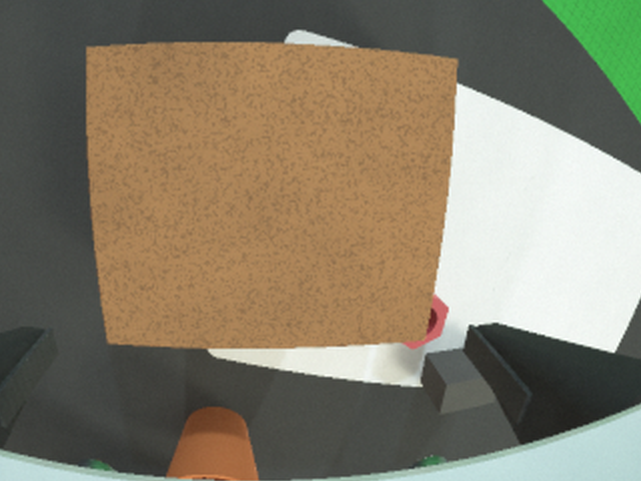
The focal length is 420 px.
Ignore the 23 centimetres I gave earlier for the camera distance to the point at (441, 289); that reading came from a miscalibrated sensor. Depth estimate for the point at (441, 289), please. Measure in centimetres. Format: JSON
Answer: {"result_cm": 29.8}
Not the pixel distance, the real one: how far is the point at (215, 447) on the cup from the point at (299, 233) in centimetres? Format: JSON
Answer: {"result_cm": 16.6}
